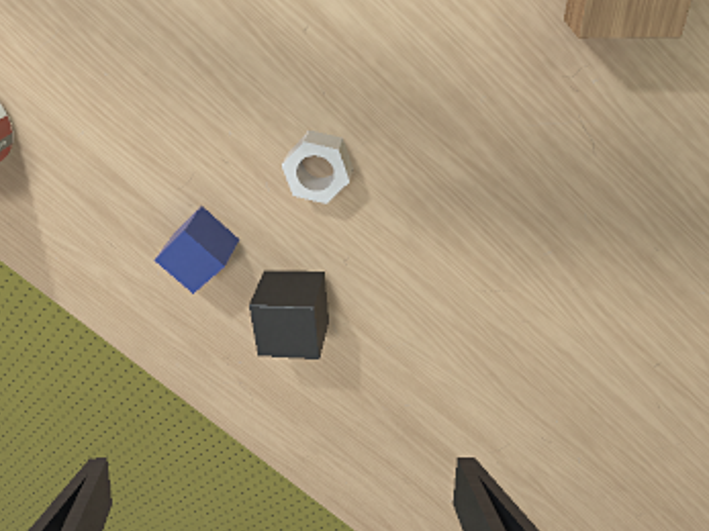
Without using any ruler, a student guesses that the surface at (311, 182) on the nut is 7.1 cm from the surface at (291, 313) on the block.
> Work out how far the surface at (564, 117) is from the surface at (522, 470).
about 30.3 cm
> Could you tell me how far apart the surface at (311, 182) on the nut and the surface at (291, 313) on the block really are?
about 9 cm
